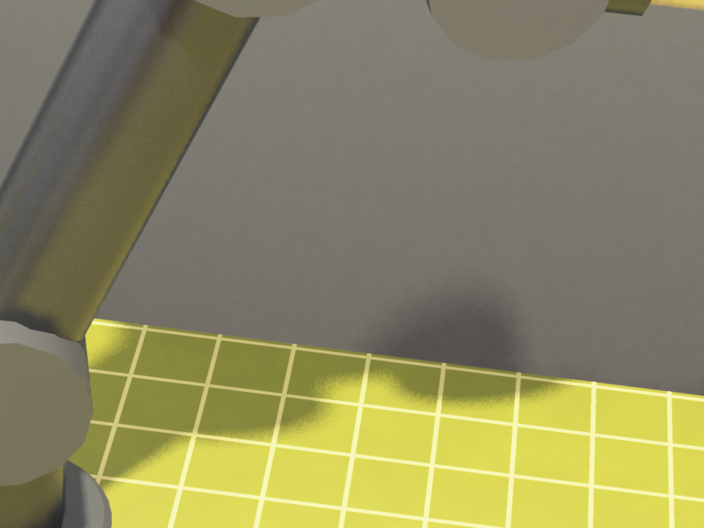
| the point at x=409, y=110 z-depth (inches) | 55.7 |
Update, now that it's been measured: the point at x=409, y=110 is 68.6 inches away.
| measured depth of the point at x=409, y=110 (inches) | 68.6 |
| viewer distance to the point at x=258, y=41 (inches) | 67.7 |
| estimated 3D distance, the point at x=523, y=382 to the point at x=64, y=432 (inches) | 17.3 |
